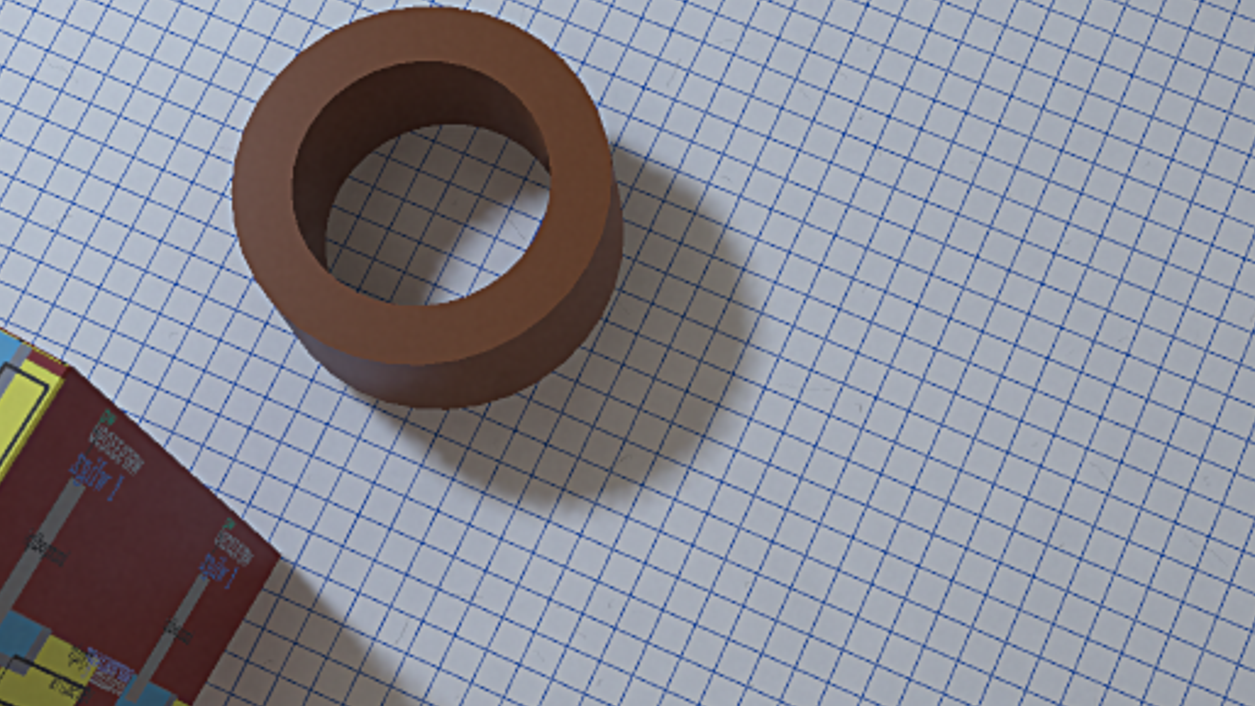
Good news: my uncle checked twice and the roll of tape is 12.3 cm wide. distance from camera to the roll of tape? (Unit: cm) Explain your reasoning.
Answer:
Physical span: about 12.3 cm (given)
Endpoints: (264, 292), (602, 122)
Apparent span = sqrt((602 - 264)^2 + (292 - 122)^2) = 378 px
Focal length: about 2210 px
Depth = focal length * physical span / apparent span = 2210 * 12.3 / 378 = 71.9 cm
